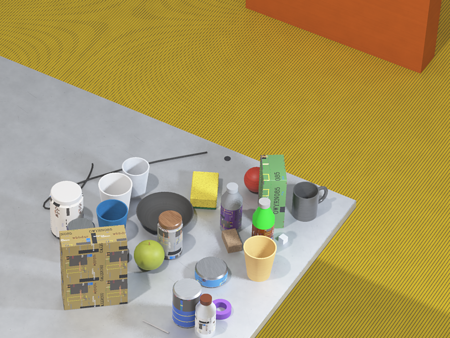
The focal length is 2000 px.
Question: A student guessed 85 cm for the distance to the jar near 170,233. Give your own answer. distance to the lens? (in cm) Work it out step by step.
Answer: Physical span ≈ 6.5 cm
Opposite edges: (157, 234), (182, 234)
Span in pixels = 182 − 157 = 25 px
Distance = focal length × physical span ÷ span in pixels = 2000 × 6.5 ÷ 25 = 520.0 cm
